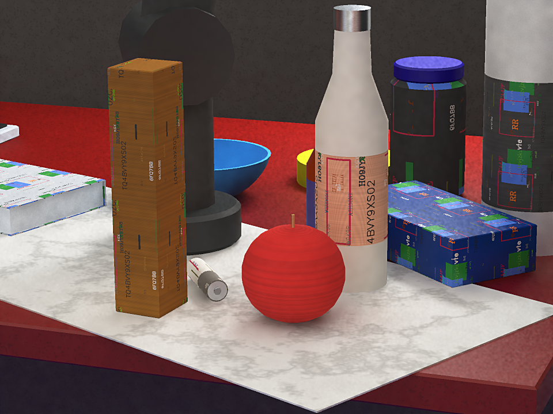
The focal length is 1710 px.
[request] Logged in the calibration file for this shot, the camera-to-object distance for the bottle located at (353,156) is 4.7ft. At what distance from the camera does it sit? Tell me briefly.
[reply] The stated value is 4.7ft.
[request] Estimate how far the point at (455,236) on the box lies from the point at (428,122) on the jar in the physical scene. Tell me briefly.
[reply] It comes to 0.9ft.
